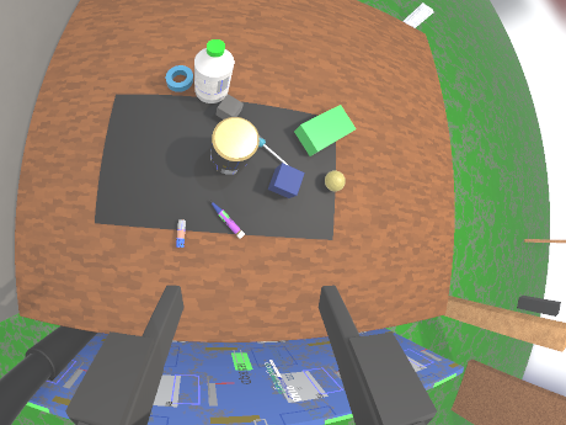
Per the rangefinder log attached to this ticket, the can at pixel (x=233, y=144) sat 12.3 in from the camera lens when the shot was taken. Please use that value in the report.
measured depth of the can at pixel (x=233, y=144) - 12.3 in.
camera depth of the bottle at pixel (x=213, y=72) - 12.2 in.
